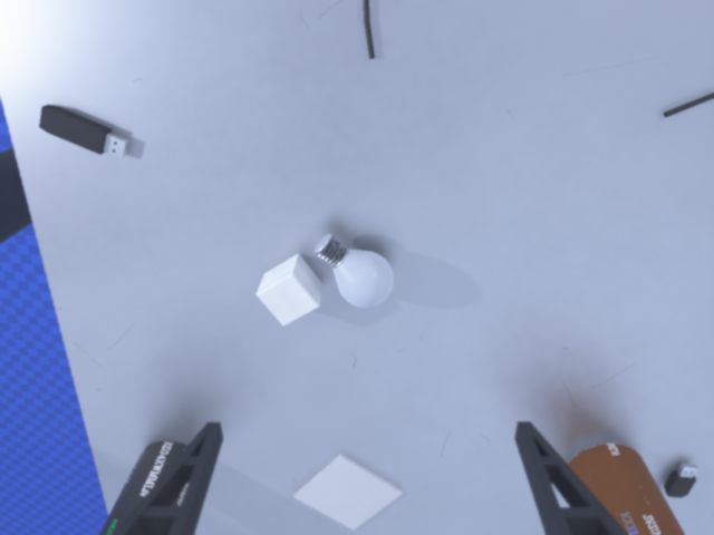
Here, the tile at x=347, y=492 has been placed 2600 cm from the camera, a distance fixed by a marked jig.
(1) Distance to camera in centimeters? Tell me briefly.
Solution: That 2600 cm doesn't fit this picture. I'd estimate 47.4 cm.
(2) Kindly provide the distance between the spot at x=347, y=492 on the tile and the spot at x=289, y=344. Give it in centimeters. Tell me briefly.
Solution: About 17.2 cm, straight-line.
